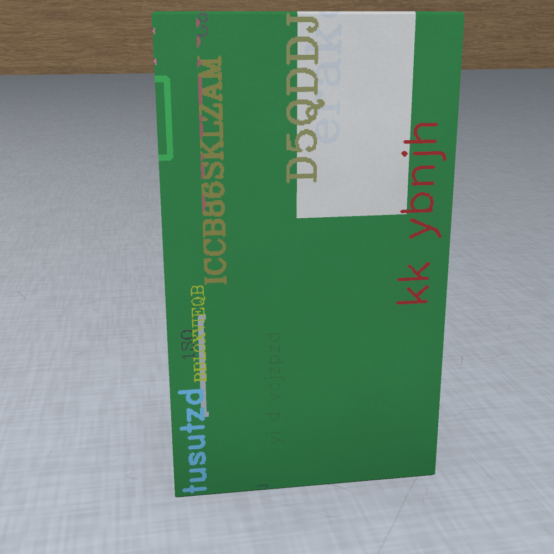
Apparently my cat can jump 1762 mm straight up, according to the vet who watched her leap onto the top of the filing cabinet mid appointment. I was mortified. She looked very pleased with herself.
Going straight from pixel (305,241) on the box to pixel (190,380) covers 59 mm.
